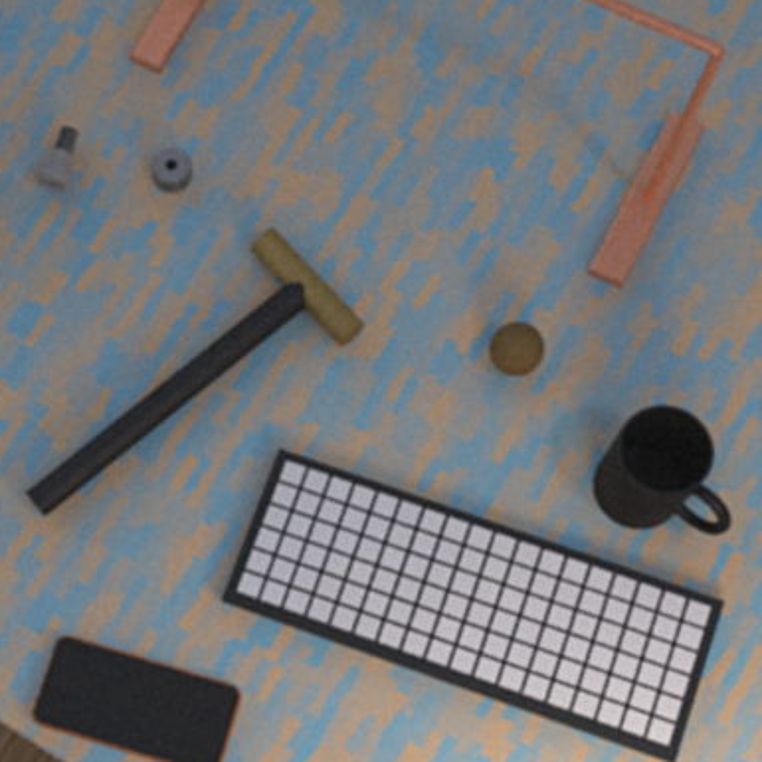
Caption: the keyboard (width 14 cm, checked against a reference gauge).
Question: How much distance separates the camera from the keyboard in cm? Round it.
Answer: 130

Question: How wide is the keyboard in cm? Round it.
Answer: 14

